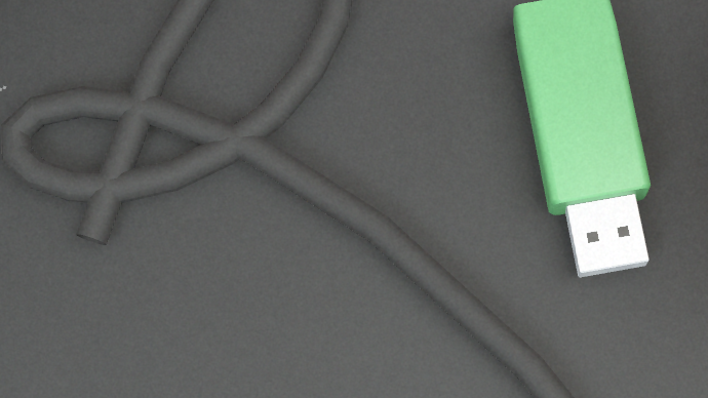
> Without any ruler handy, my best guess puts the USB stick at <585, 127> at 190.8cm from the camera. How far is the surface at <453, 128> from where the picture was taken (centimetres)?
26.3cm.
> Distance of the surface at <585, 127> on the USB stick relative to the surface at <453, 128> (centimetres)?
2.5cm.
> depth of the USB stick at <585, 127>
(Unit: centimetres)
25.1cm.
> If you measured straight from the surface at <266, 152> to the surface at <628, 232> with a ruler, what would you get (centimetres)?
6.4cm.
